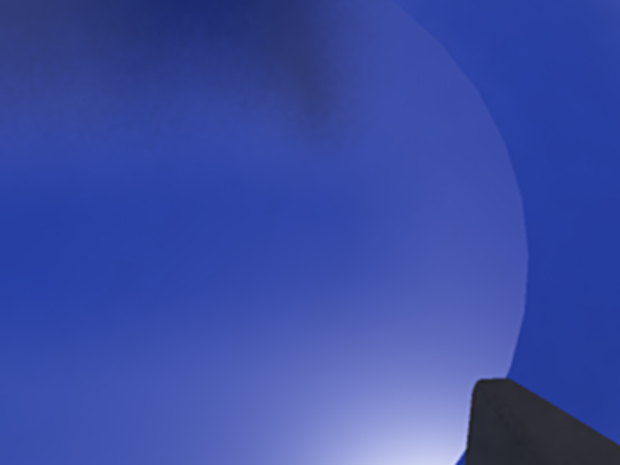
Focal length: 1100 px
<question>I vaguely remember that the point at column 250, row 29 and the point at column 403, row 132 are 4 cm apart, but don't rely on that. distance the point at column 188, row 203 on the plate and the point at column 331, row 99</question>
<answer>about 3 cm</answer>
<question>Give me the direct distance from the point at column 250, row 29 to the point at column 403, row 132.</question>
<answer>about 3.1 cm</answer>
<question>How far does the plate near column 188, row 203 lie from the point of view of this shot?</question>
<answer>about 18.8 cm</answer>
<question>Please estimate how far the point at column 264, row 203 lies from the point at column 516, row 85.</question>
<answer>about 4.6 cm</answer>
